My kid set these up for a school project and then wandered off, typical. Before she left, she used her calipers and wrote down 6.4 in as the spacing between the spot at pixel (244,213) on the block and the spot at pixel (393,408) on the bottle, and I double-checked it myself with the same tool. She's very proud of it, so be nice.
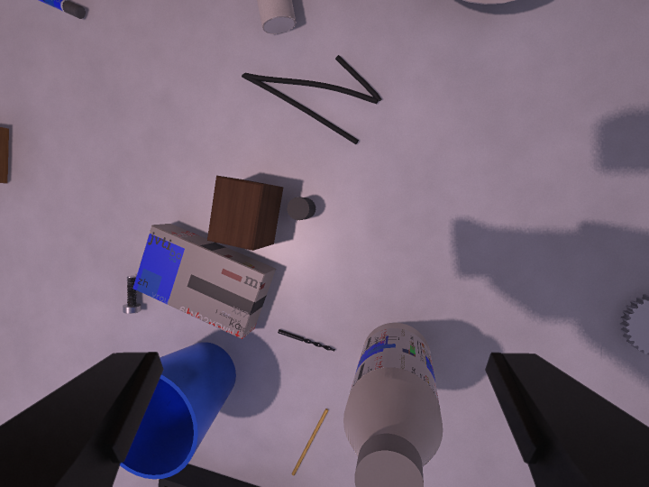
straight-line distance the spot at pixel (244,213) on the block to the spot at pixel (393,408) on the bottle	6.4 in
